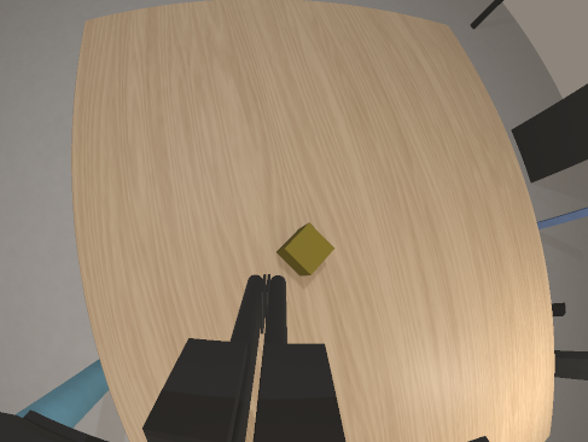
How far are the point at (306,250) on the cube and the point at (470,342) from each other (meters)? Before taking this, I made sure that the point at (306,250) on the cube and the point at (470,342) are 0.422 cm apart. I think there's been a mix-up: it looks like 0.422 metres, not 0.422 cm.
